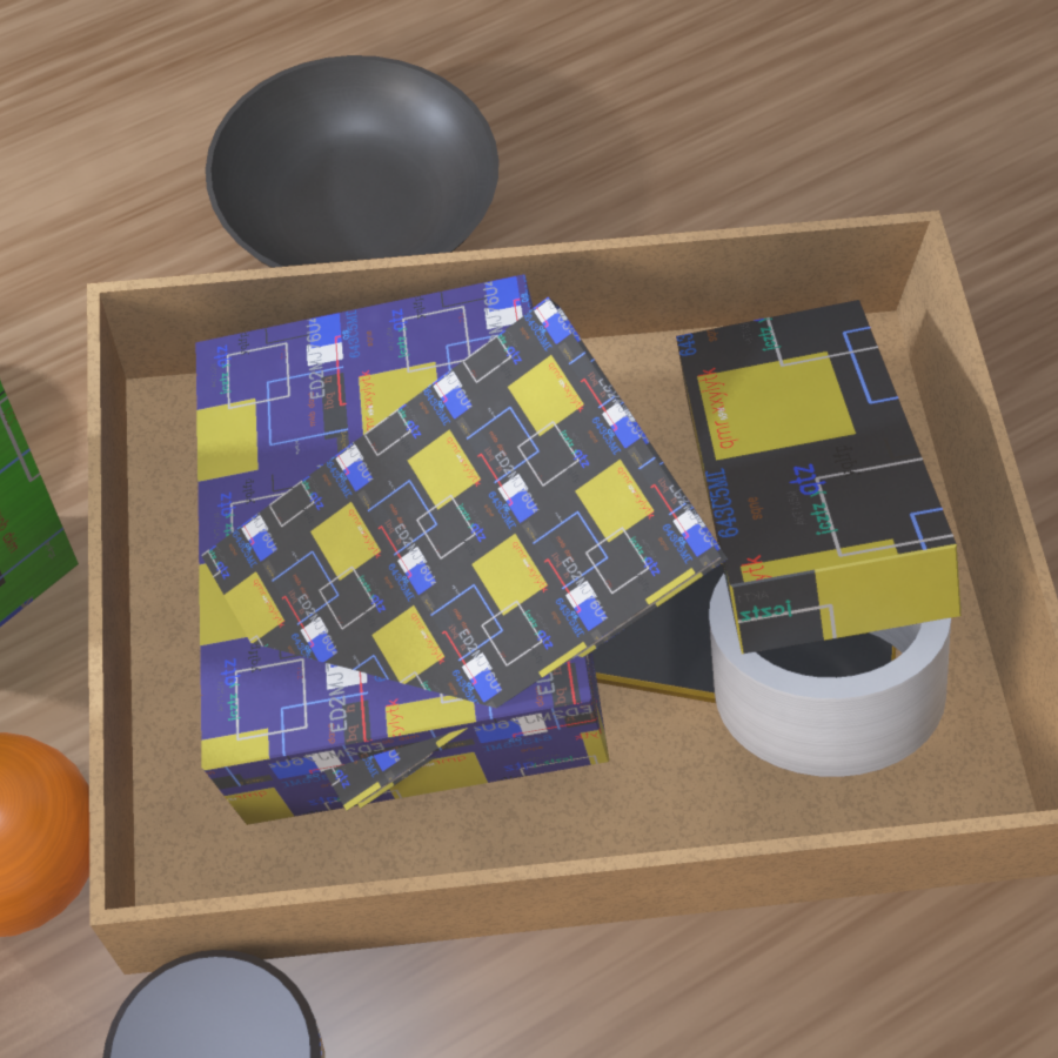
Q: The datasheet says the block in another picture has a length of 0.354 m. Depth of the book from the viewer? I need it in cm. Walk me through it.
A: True span ≈ 16.4 cm
Edges: (302, 655), (640, 426)
Apparent span = √((640 − 302)² + (655 − 426)²) = 408 px
Focal length ≈ 1710 px
Distance = focal length × true span / apparent span = 1710 × 16.4 / 408 = 68.7 cm
